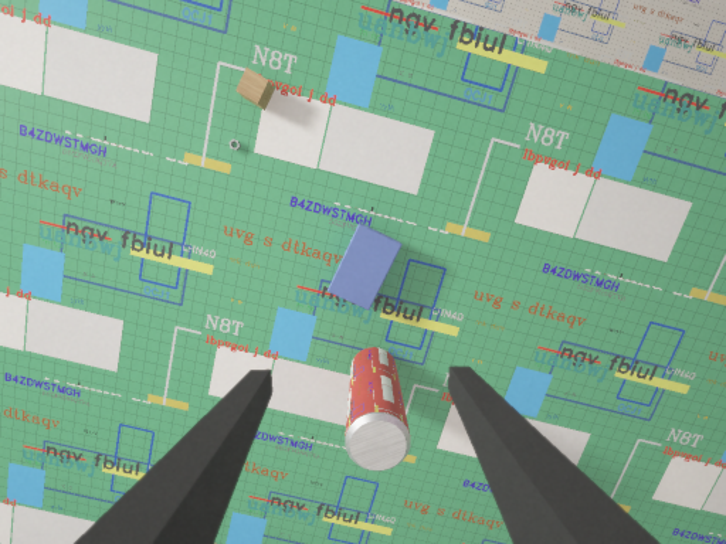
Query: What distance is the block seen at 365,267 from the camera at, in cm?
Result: 34 cm
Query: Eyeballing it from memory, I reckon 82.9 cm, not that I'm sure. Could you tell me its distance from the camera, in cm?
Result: 34 cm
